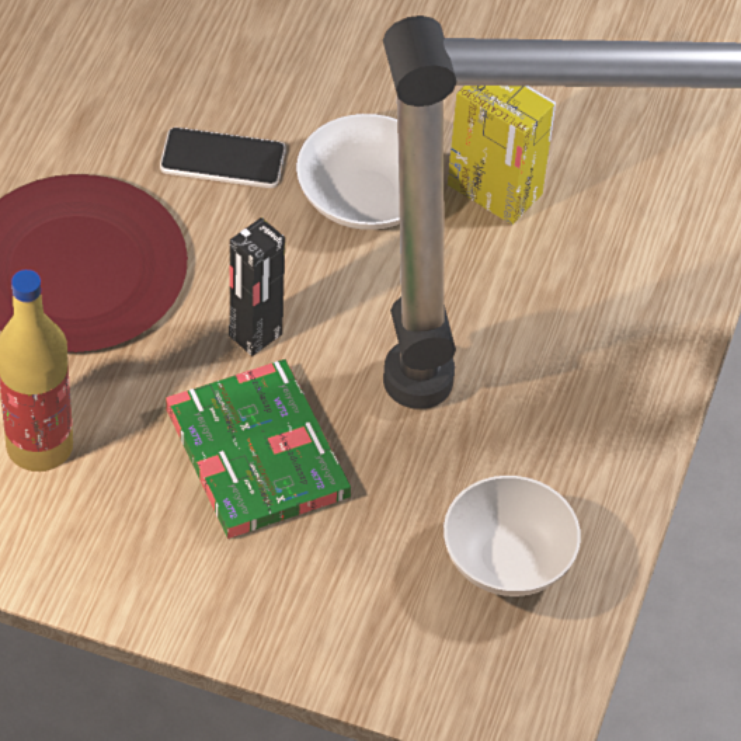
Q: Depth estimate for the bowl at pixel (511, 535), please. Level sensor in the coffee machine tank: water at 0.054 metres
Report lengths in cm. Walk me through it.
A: Real size ~ 13.9 cm
Endpoints: (466, 489), (556, 580)
Size in the image = sqrt((556 - 466)**2 + (580 - 489)**2) = 128 px
Focal length ~ 2950 px
Depth = focal length * real size / size in the image = 2950 * 13.9 / 128 = 320.4 cm
